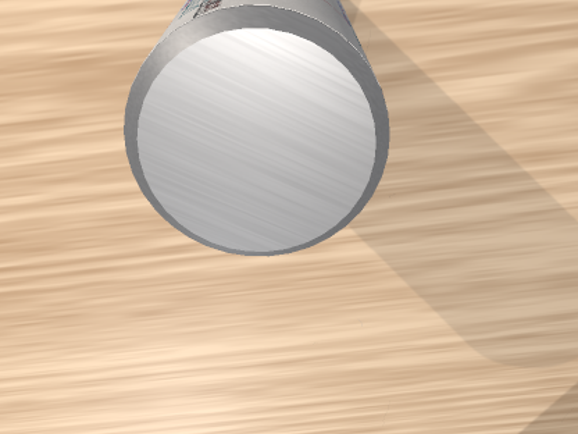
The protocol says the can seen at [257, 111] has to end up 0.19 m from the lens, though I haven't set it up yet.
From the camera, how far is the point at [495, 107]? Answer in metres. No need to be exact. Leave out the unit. 0.28
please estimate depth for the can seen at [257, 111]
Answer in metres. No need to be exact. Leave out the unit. 0.15
